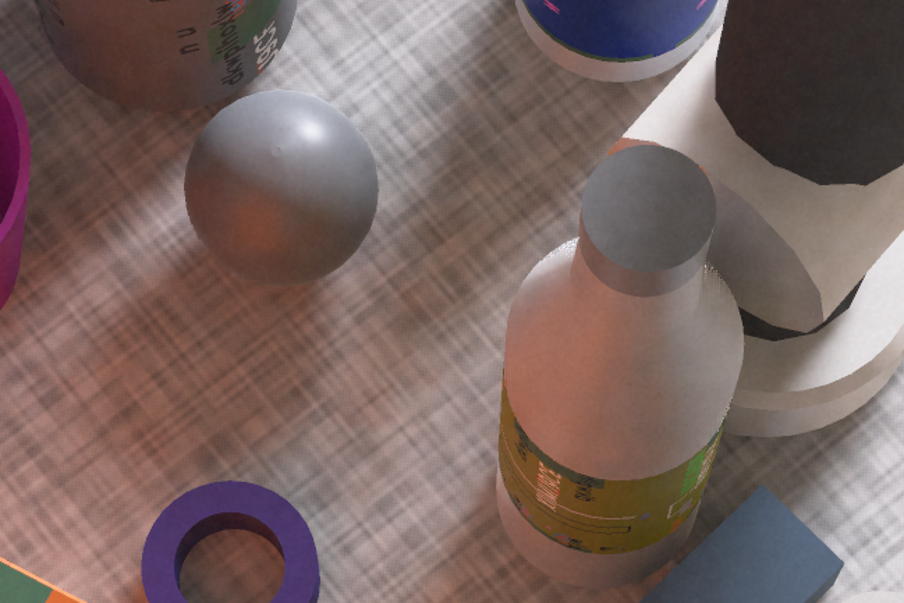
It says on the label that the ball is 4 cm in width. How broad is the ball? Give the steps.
Real size = 4.0 cm, as given
There's nothing to calculate: the width is 4.0 cm.
